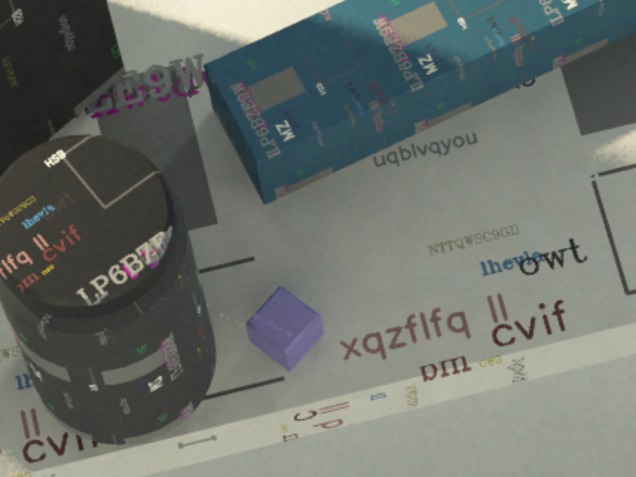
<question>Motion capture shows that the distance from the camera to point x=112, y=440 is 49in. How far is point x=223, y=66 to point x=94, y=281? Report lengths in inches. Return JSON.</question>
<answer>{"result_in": 6.8}</answer>
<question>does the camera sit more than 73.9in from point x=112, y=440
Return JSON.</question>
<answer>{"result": false}</answer>
